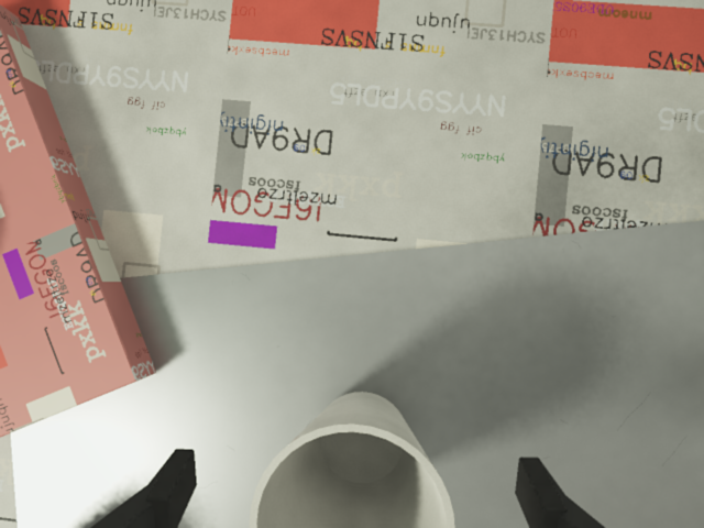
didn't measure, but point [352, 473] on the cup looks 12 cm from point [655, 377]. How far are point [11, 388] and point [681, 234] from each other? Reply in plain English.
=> Somewhere around 40.3 cm.
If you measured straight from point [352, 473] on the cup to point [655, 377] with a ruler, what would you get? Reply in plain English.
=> Around 18.8 cm.
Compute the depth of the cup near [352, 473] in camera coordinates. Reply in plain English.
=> 30.6 cm from the camera.
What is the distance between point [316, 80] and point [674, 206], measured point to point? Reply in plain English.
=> roughly 23 cm
